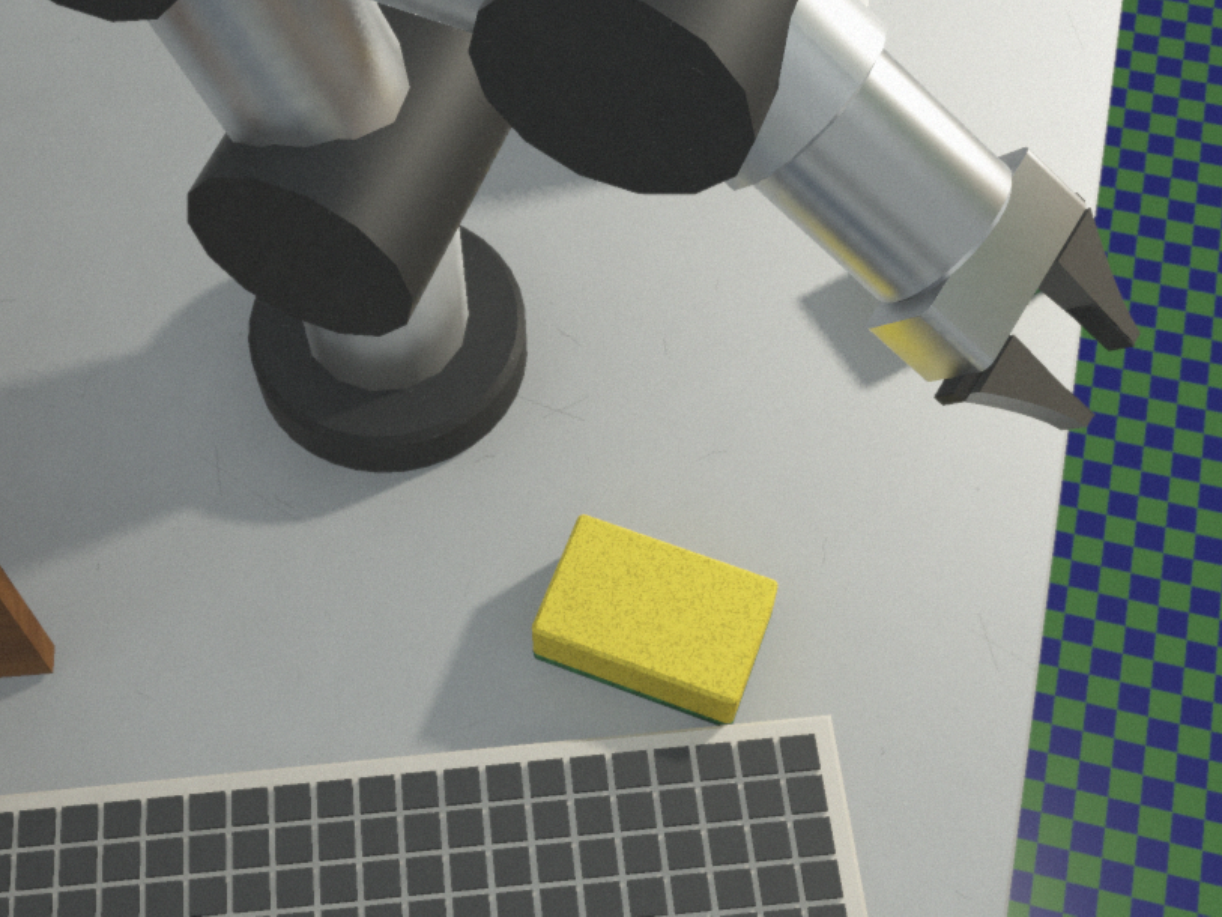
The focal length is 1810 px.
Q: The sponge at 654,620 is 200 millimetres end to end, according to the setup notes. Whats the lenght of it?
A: 200 millimetres
